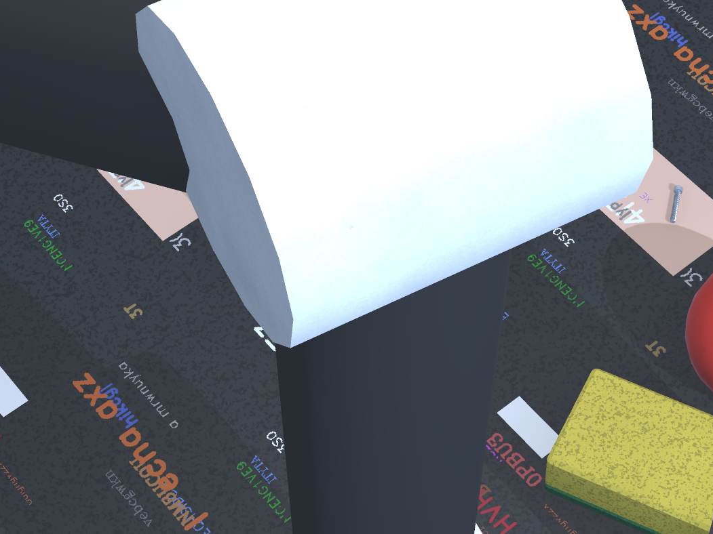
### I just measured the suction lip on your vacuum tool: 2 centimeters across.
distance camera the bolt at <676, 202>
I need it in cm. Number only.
99

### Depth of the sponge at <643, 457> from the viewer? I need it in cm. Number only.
87.6

